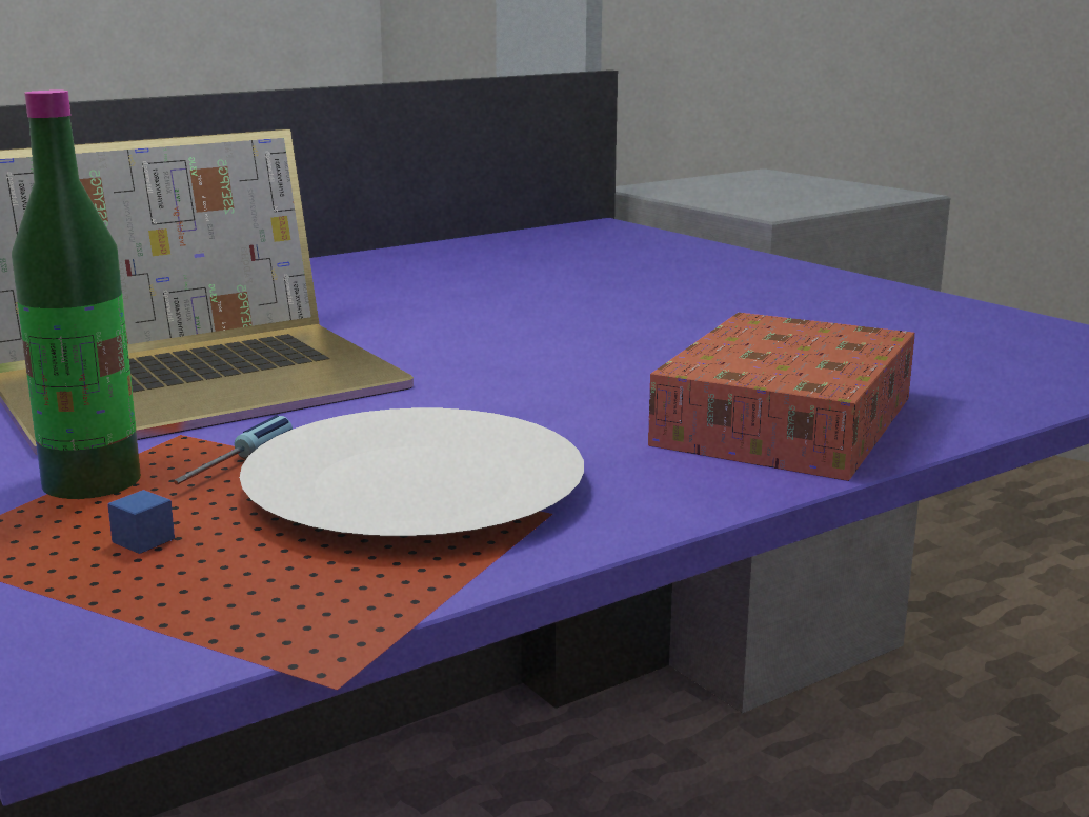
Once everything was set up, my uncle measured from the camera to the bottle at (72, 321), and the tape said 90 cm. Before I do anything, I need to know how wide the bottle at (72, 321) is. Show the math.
Depth: about 90.0 cm (as stated)
Edge pixels: (17, 299), (122, 288)
Size in the image = sqrt((122 - 17)^2 + (299 - 288)^2) = 106 px
Focal length: about 1220 px
Real size = depth * size in the image / focal length = 90.0 * 106 / 1220 = 7.8 cm
